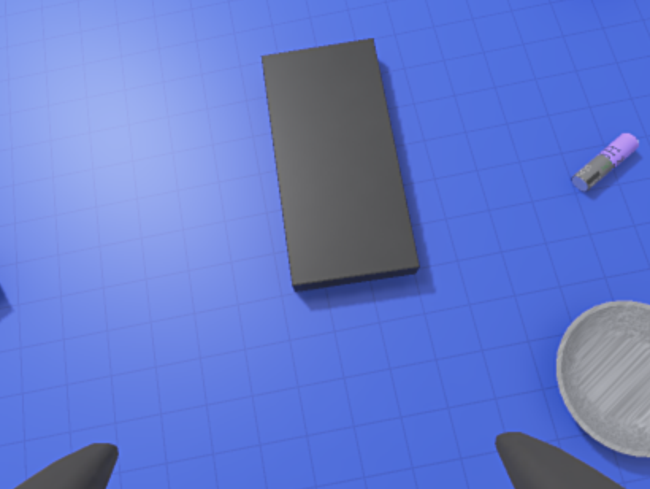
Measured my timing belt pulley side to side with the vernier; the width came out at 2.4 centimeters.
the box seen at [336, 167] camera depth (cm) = 39.7
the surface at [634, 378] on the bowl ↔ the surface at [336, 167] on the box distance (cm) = 23.6
